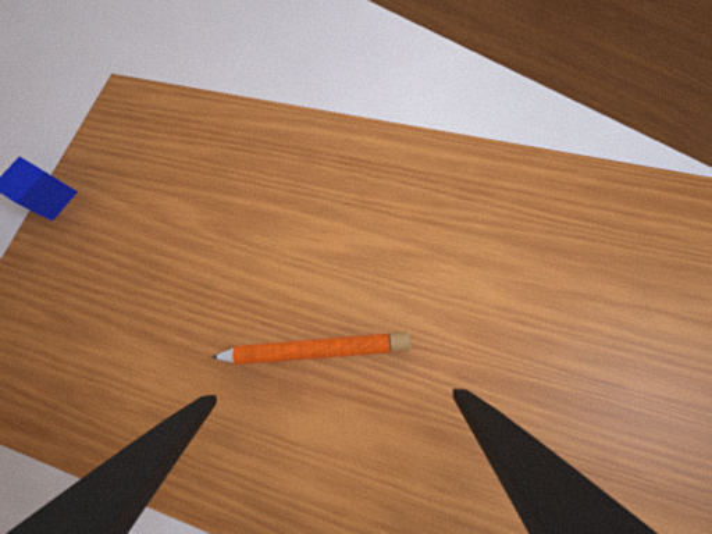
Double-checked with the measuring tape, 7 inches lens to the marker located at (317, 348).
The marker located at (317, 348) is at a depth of 7 inches.
